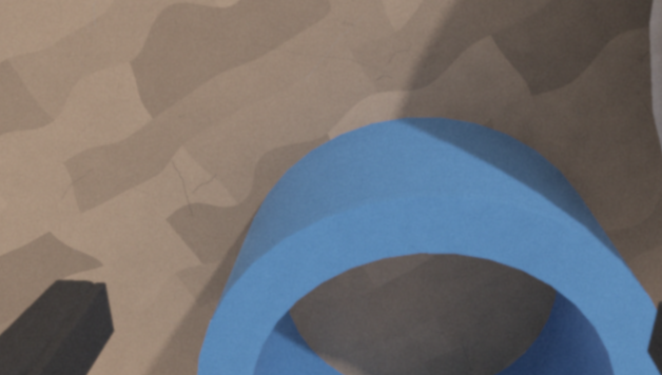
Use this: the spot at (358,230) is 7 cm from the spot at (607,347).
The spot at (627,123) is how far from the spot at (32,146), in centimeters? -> 19.4 cm
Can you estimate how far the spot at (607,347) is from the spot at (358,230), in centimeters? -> 7 cm
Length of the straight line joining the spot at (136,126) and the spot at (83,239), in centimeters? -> 4.9 cm
